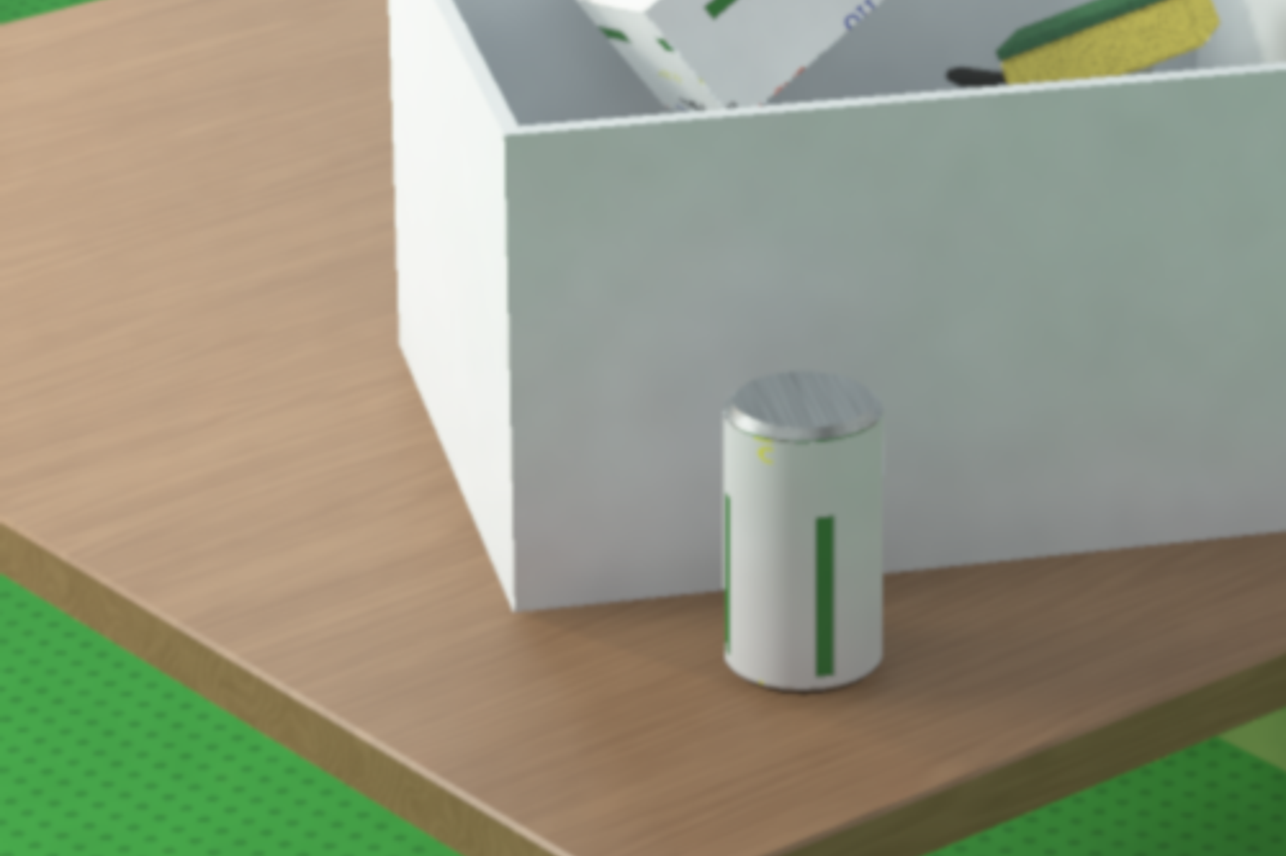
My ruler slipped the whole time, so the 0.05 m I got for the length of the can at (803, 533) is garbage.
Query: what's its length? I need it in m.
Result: 0.13 m
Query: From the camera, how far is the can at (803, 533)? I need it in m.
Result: 2.31 m
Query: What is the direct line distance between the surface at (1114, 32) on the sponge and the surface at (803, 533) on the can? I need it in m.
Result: 0.33 m
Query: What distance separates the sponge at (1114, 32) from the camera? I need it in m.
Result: 2.53 m
